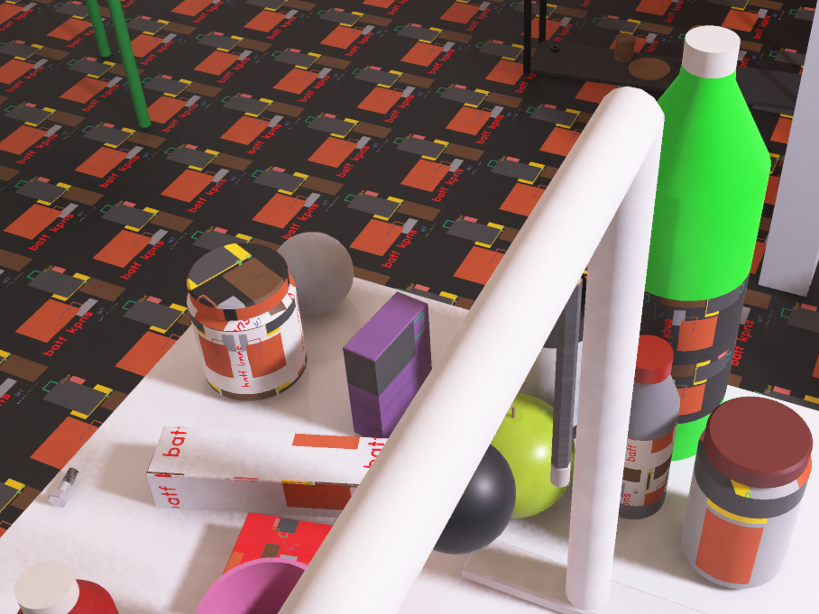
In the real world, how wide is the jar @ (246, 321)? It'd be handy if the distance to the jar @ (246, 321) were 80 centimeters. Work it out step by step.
Depth ≈ 81.0 cm
Edge pixels: (195, 334), (298, 308)
Span in the image = √((298 - 195)² + (334 - 308)²) = 106 px
Focal length ≈ 1120 px
Real span = depth × span in the image / focal length = 81.0 × 106 / 1120 = 7.7 cm
